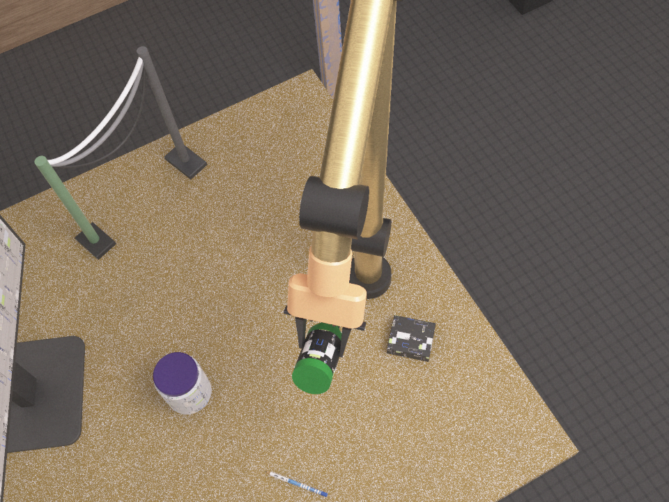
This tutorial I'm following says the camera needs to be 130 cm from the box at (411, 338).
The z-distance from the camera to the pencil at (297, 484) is 140 cm.
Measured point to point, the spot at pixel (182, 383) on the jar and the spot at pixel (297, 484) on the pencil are 28 cm apart.
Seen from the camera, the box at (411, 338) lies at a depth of 149 cm.
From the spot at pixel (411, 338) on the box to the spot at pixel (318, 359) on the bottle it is 43 cm.
